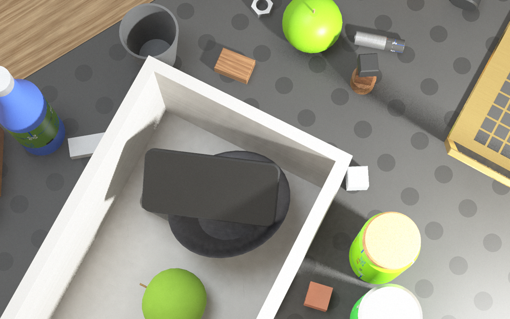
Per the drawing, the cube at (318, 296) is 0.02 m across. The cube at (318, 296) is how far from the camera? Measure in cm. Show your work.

True span = 2.0 cm (given)
Edges: (306, 293), (329, 299)
Span in pixels = √((329 - 306)² + (299 - 293)²) = 24 px
Focal length ≈ 980 px
Depth = focal length × true span / span in pixels = 980 × 2.0 / 24 = 81.7 cm
